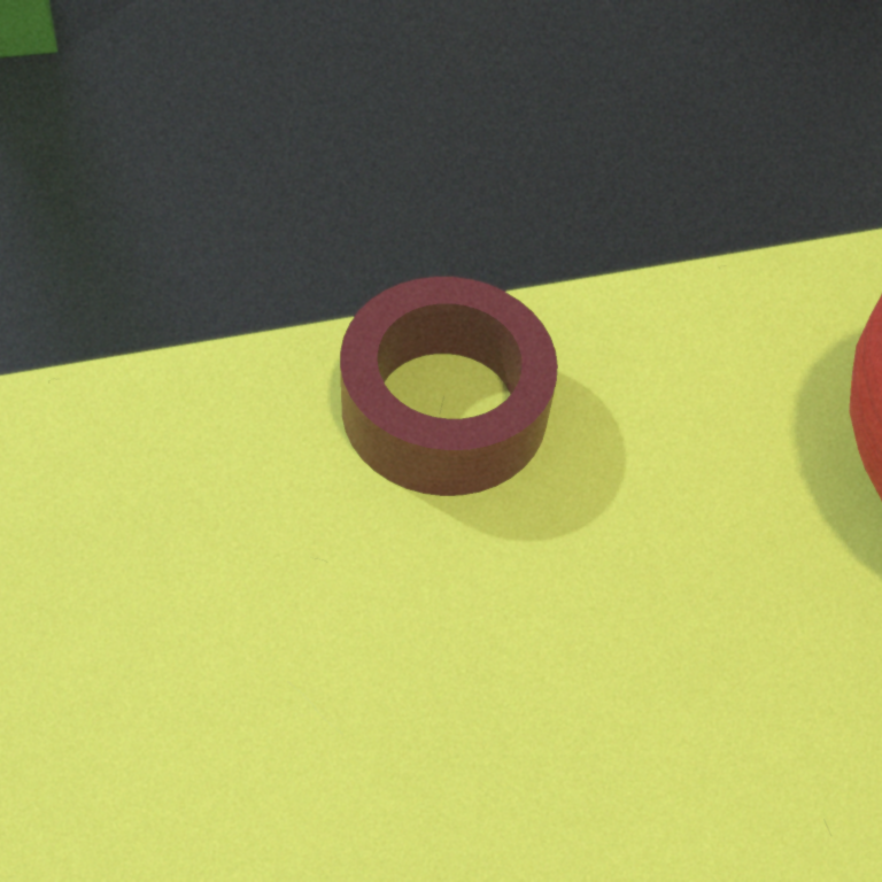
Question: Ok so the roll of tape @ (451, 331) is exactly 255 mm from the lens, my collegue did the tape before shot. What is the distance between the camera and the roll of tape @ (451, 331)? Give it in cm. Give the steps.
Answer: Depth ≈ 25.5 cm (given)
Answer: 25.5 cm
